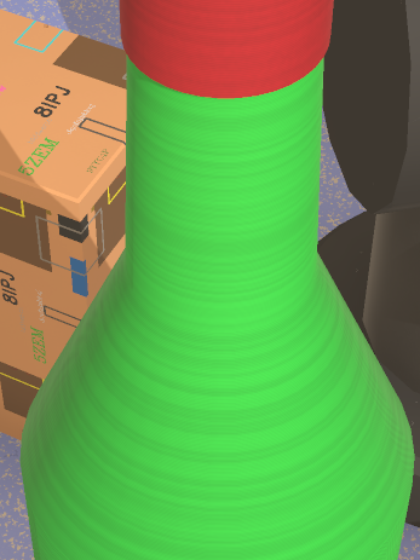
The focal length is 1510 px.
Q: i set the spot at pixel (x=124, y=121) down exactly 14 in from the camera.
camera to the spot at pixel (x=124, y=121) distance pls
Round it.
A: 14 in.
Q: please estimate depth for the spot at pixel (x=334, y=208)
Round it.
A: Approximately 19 in.
